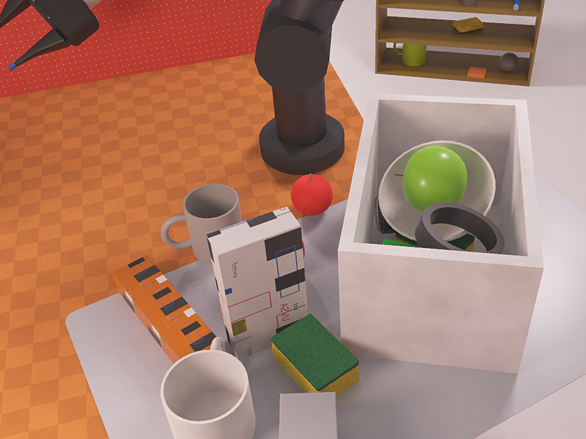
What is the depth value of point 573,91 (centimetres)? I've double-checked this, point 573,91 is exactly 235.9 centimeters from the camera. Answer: Depth: 235.9 centimeters.
